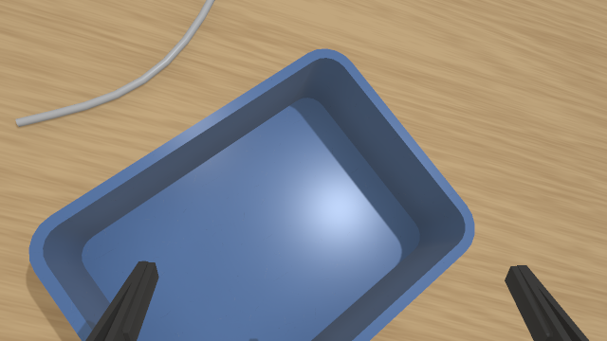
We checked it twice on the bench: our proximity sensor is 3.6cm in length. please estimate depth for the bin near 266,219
31.3cm
